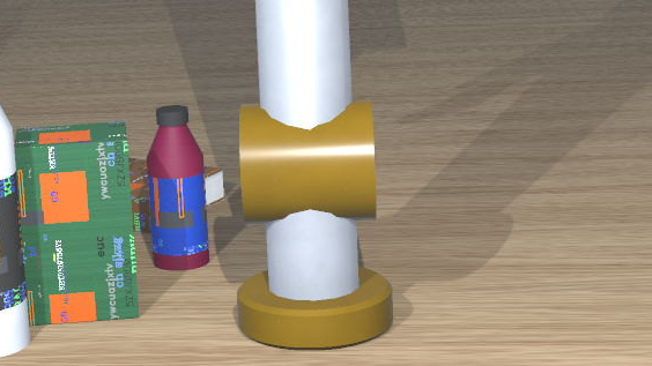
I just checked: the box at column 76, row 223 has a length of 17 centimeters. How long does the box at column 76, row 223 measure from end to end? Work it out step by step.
Real size ≈ 17.0 cm (given)
There's nothing to calculate: the length is 17.0 cm.
